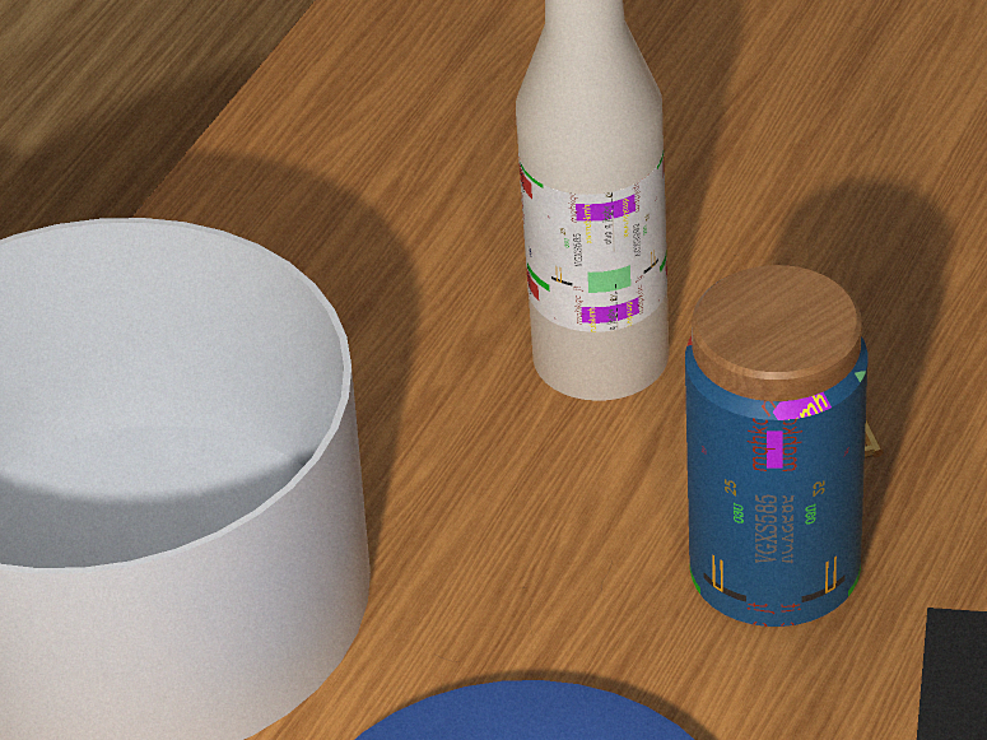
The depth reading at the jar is 122 cm.
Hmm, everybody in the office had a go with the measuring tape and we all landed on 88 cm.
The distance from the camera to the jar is 88 cm.
